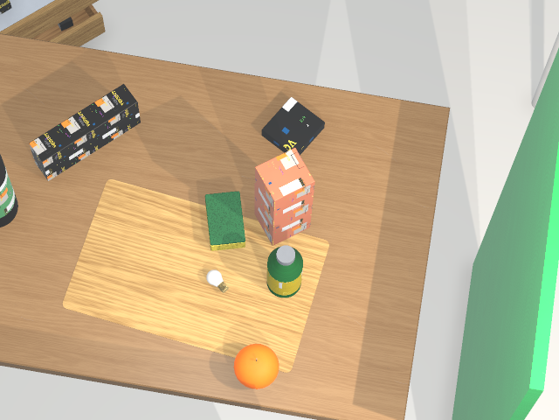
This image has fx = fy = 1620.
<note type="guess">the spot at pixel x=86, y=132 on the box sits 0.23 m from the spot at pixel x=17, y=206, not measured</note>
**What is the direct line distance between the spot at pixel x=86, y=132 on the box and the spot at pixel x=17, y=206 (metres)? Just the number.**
0.17

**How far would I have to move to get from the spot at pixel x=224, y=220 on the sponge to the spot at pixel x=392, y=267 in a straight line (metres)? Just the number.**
0.29

